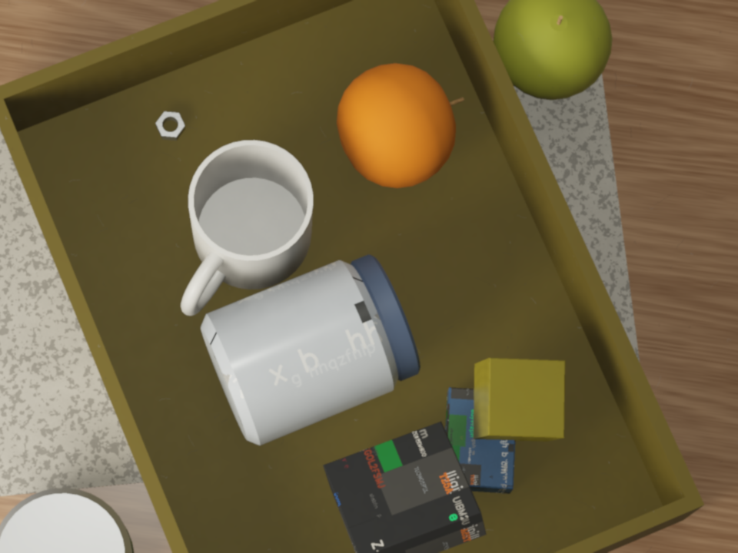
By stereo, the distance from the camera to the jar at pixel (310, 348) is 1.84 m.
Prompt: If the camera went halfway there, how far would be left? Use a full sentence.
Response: It works out to 0.92 m.

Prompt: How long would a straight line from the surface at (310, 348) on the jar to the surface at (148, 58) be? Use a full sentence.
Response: The direct distance between the surface at (310, 348) on the jar and the surface at (148, 58) works out to 0.3 m.

